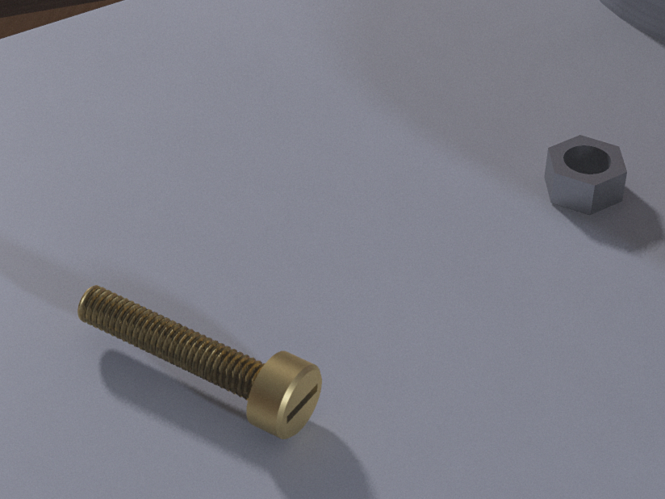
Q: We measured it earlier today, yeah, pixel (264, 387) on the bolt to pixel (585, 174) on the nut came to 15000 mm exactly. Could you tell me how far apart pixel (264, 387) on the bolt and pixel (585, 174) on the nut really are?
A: Roughly 99 mm. The 15000 mm figure must have the wrong number or unit.
